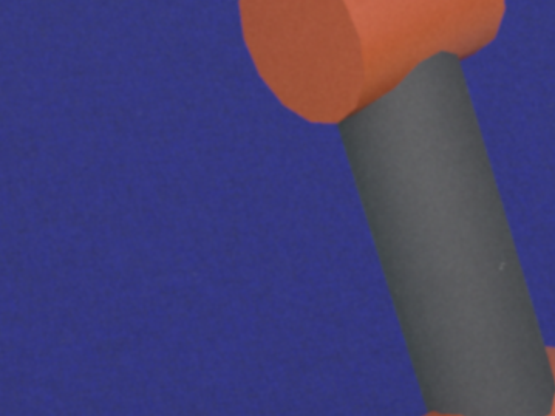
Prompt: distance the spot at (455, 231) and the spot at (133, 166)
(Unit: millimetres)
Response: approx 1636 mm

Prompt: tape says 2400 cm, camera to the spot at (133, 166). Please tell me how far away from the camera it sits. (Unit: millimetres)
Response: It looks closer to 2446 mm, so I'd double-check that 2400 cm.

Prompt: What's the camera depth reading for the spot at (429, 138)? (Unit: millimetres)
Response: It's 817 mm away.

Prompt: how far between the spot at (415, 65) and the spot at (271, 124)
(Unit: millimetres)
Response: About 1708 mm, straight-line.

